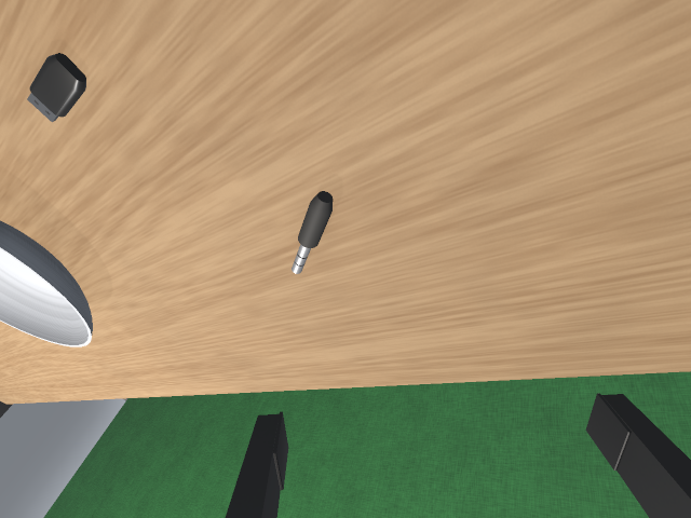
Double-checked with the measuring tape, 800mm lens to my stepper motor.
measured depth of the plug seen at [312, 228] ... 195mm
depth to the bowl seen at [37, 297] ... 384mm
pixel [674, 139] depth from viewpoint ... 130mm
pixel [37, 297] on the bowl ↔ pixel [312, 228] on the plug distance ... 350mm
